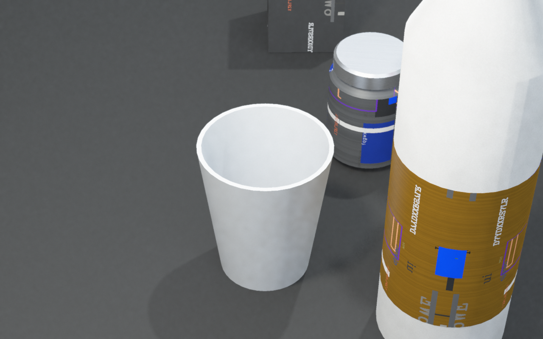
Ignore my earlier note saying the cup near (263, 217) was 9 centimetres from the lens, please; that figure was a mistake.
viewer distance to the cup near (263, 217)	72 centimetres
